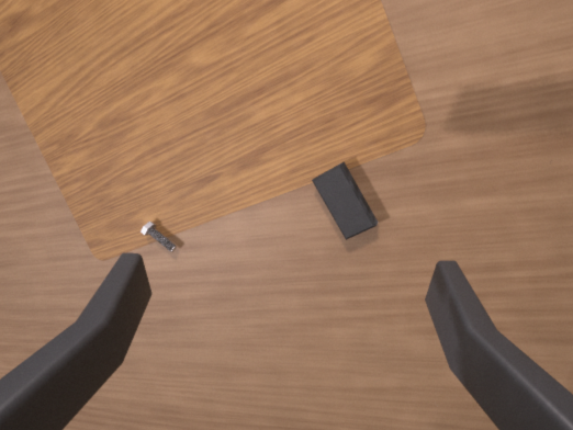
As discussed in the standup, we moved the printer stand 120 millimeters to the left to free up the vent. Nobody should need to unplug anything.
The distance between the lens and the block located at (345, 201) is 208 millimeters.
